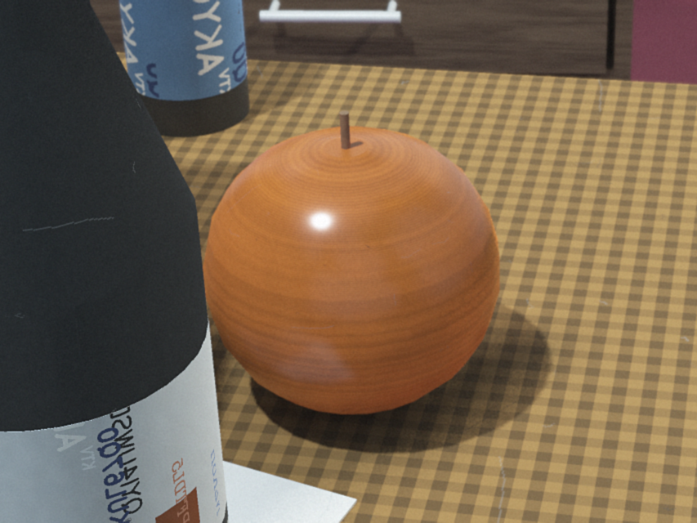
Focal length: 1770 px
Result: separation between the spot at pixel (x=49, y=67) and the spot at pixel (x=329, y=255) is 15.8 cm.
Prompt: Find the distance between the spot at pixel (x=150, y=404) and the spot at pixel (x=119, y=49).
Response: The spot at pixel (x=150, y=404) and the spot at pixel (x=119, y=49) are 133.1 cm apart.

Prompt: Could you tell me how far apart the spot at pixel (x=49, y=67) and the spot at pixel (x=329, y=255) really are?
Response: Between the spot at pixel (x=49, y=67) and the spot at pixel (x=329, y=255), the distance is 15.8 cm.

